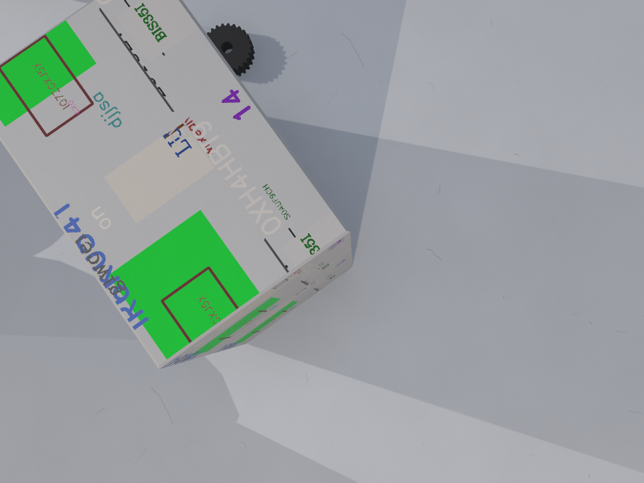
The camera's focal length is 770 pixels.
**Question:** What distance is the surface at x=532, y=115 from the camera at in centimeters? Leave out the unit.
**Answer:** 36

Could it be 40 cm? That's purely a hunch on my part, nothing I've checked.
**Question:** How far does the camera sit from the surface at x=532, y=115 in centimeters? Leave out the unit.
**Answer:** 36

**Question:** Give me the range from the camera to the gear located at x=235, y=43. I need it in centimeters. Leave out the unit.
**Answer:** 35.9

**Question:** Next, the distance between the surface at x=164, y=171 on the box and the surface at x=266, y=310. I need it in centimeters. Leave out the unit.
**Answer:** 7.1

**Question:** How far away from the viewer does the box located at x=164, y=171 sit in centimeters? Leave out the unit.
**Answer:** 20.3

